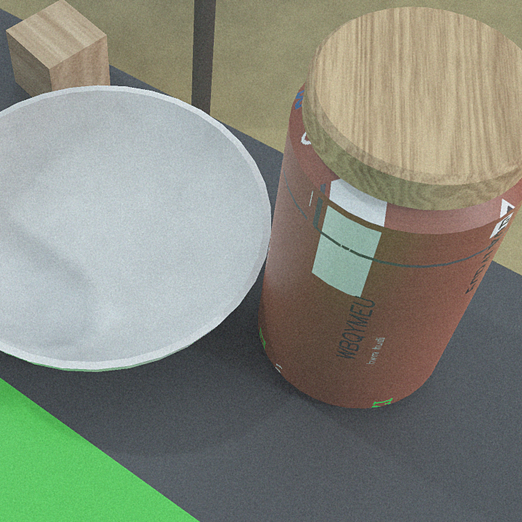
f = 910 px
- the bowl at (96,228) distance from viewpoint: 396 mm.
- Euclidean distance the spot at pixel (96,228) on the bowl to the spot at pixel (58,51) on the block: 85 mm.
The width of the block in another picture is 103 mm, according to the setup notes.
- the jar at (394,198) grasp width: 69 mm.
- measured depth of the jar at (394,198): 247 mm.
